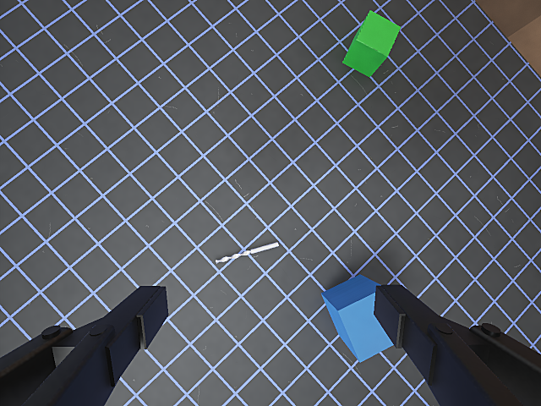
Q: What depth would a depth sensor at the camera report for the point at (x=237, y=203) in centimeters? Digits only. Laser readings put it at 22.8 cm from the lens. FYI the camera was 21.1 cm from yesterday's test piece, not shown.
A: 22.8
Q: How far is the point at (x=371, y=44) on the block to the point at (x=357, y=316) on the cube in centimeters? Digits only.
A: 23.8
